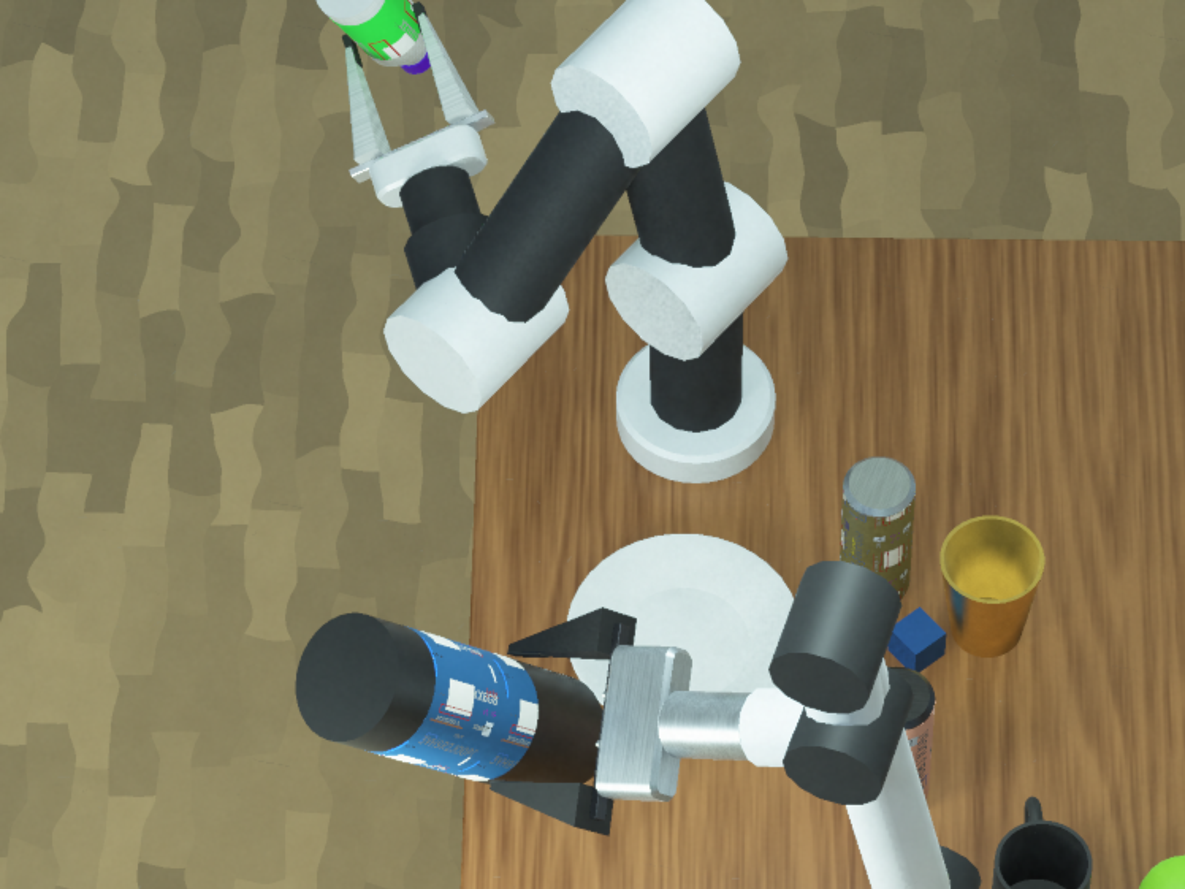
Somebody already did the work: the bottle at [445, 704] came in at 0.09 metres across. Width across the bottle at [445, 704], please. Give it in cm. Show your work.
Real span ≈ 9.0 cm (your figure)
Answer: 9.0 cm
